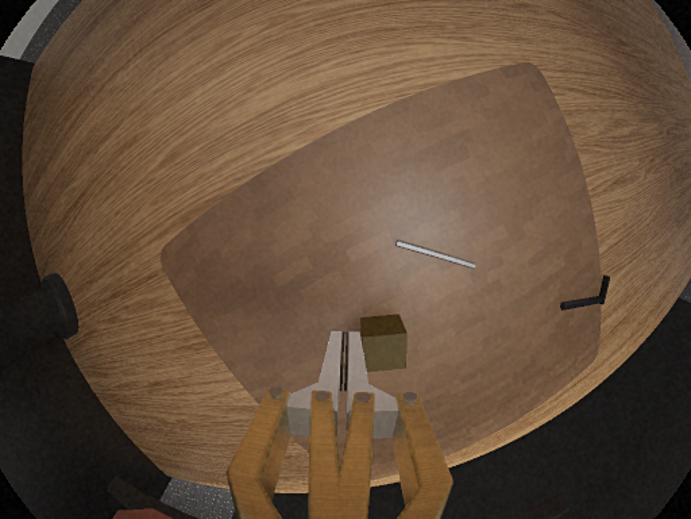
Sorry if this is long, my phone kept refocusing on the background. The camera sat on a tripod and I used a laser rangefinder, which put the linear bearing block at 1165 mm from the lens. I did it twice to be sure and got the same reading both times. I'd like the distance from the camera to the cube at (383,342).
140 mm
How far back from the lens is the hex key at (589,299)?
155 mm
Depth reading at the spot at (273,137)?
140 mm
